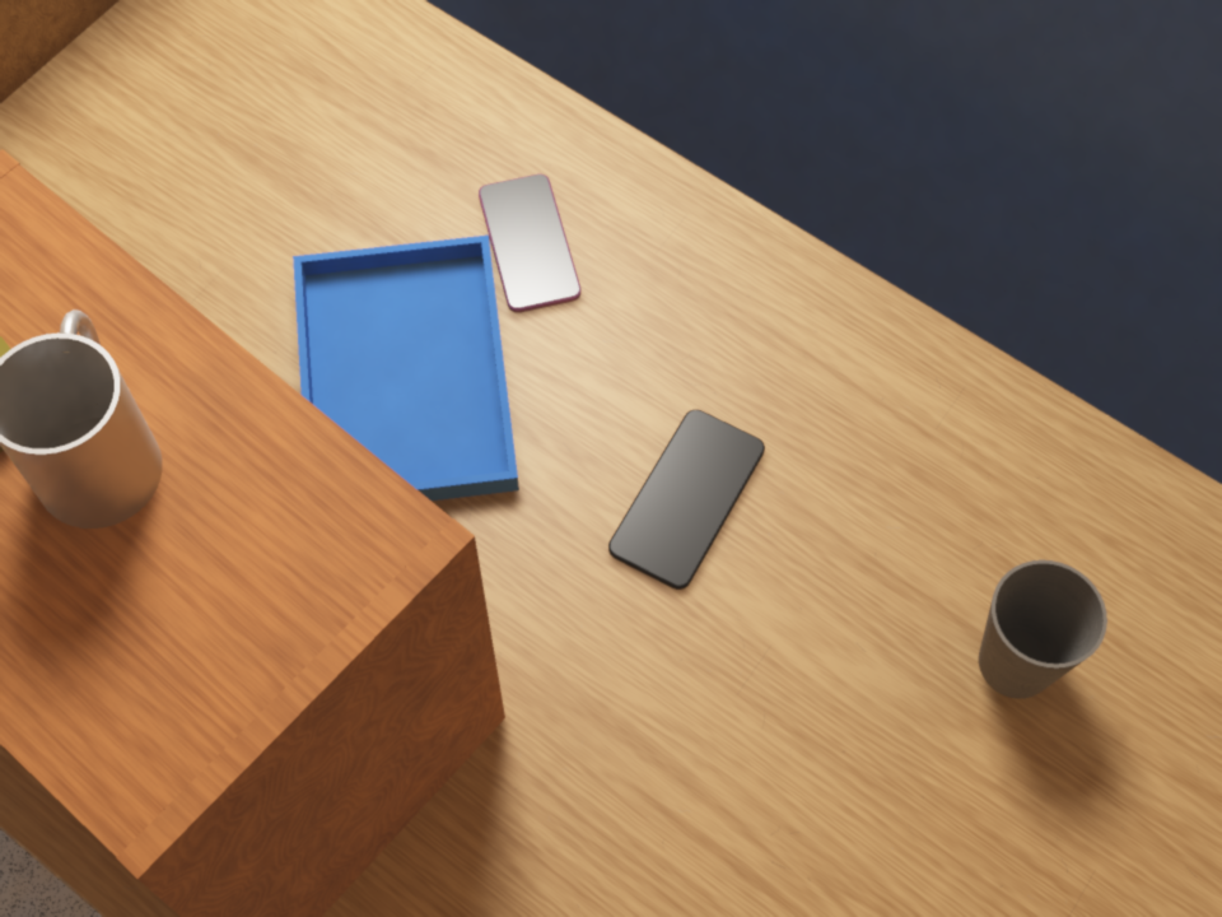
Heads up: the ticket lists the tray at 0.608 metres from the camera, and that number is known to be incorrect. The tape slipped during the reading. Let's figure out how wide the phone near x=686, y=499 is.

My estimate is 0.077 metres.

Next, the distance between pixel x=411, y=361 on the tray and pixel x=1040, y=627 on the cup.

0.593 metres

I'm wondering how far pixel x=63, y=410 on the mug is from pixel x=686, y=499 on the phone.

They're about 0.572 metres apart.

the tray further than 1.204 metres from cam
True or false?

true

